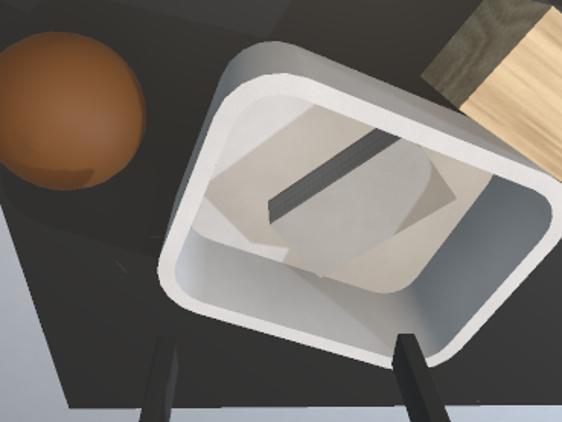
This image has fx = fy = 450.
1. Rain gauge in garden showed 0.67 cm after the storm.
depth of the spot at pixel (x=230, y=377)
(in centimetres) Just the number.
33.6
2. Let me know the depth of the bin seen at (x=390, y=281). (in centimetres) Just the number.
28.9
